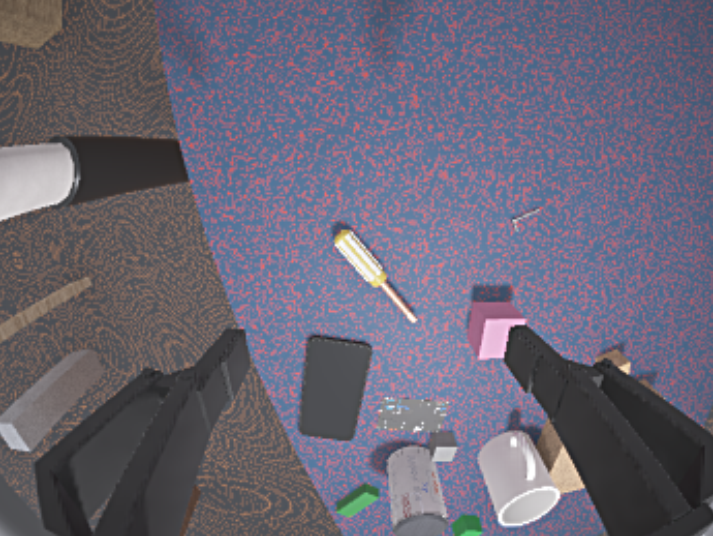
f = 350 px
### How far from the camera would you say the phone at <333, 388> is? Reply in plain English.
The depth of the phone at <333, 388> is 38.9 cm.

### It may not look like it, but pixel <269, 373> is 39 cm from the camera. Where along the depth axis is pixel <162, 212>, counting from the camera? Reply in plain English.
Pixel <162, 212> sits 114.1 cm from the camera.

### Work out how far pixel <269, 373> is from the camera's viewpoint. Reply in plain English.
Relative to the camera, pixel <269, 373> sits at a depth of 39 cm.

